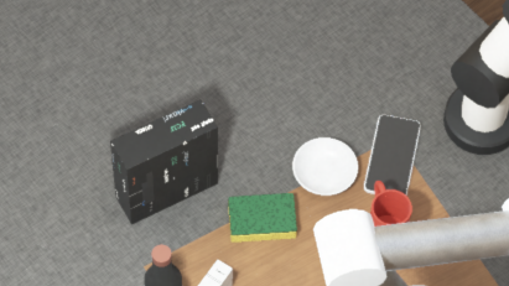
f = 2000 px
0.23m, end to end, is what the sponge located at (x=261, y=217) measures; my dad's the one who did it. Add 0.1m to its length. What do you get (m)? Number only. 0.33
